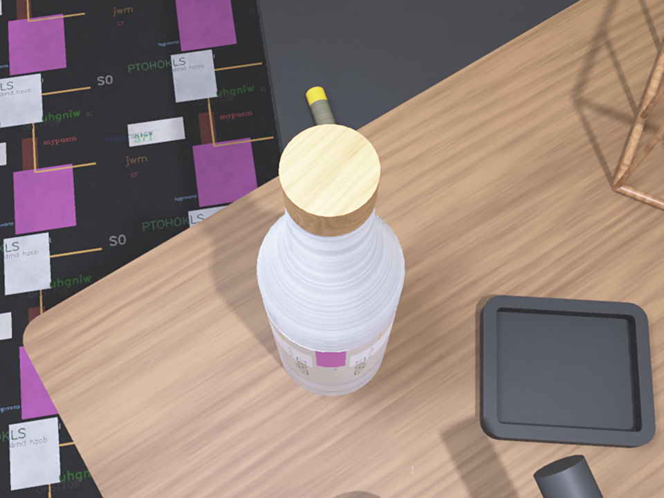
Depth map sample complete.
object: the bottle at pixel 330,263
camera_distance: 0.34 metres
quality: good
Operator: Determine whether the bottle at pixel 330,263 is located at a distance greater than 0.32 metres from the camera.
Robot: yep
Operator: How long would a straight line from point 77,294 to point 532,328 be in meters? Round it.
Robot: 0.32
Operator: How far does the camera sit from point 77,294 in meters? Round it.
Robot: 0.58
